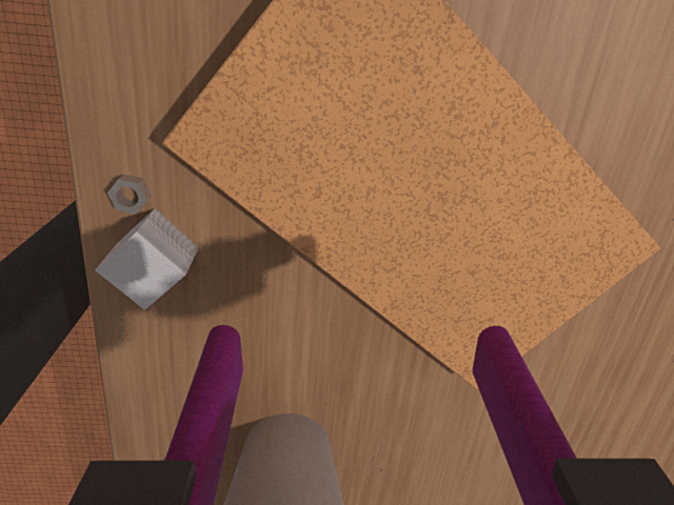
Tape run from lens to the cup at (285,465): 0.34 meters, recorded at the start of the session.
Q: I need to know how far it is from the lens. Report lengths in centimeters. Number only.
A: 34
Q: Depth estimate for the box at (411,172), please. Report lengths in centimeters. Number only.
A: 28.1
